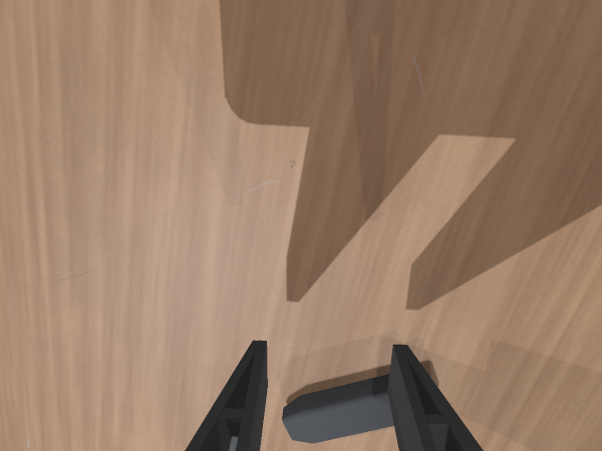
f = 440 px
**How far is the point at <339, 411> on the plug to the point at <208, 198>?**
Approx. 7 centimeters

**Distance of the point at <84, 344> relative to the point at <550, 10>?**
Approx. 14.6 centimeters

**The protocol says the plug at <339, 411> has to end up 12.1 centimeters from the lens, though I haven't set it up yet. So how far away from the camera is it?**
Approx. 12.5 centimeters

